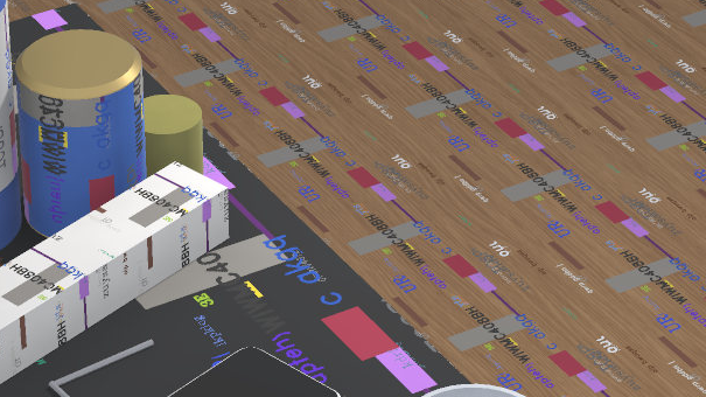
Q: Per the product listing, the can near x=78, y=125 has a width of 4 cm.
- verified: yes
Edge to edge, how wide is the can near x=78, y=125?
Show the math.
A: Physical size = 4.0 cm (given)
So the width is 4.0 cm.
